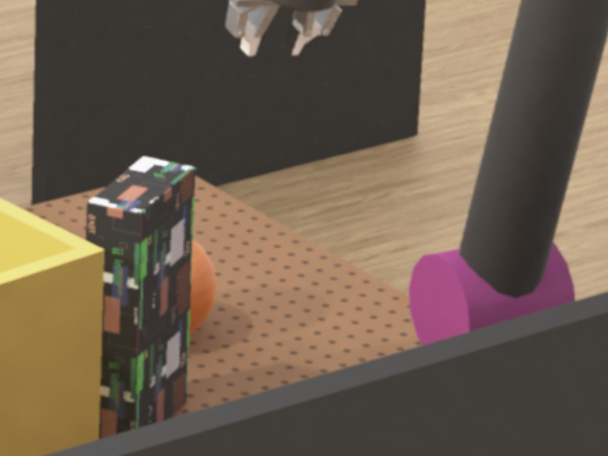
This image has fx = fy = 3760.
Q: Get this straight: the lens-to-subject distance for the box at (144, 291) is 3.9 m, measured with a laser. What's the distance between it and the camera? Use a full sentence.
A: The camera sees the box at (144, 291) at a depth of 3.9 m.
